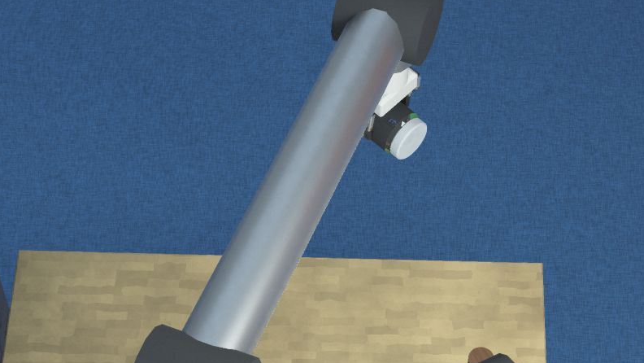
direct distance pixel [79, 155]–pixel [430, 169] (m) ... 0.65
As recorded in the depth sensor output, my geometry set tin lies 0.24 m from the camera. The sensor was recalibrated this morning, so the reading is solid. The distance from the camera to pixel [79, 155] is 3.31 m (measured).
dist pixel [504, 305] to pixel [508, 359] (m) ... 0.6
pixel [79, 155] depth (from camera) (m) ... 3.31
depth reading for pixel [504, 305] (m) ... 2.37
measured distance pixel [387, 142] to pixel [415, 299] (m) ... 0.22
